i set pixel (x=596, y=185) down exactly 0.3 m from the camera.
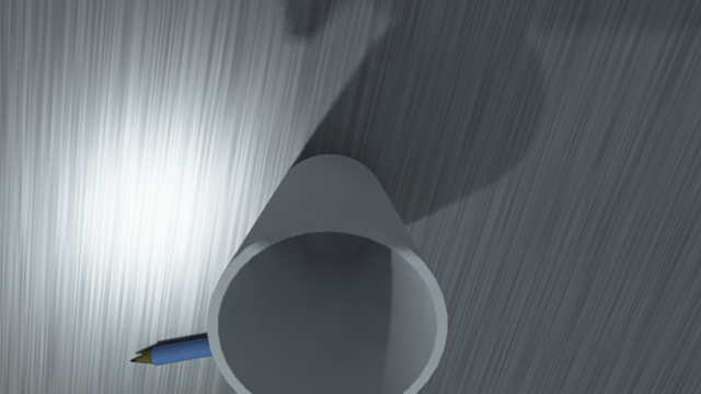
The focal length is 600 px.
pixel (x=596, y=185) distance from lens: 0.3 m
